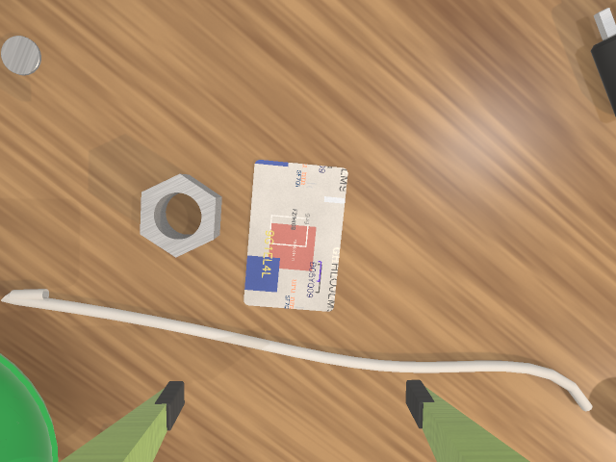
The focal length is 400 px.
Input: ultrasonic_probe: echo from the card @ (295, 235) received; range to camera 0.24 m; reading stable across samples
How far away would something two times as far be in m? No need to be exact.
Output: 0.48 m
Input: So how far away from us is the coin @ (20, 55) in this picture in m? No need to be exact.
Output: 0.22 m
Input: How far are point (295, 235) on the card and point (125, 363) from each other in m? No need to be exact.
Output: 0.13 m
